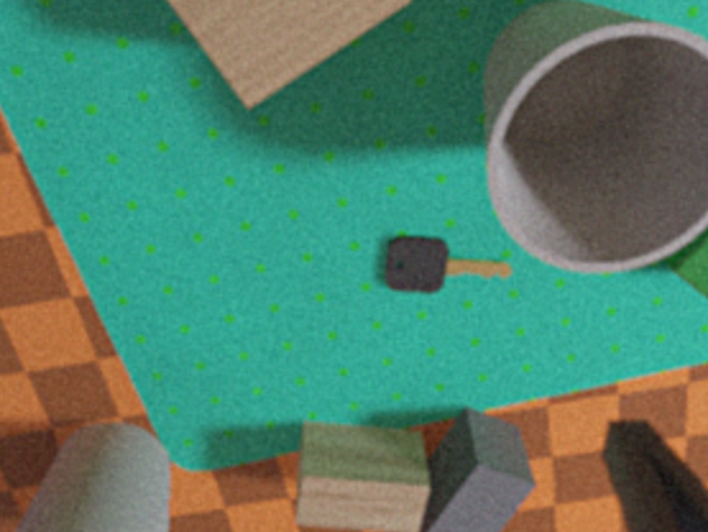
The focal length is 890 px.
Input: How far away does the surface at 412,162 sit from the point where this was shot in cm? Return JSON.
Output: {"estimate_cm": 34}
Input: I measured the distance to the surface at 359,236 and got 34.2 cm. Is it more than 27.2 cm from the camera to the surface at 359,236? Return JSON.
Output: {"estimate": true}
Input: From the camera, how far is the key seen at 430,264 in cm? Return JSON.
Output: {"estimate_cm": 34.5}
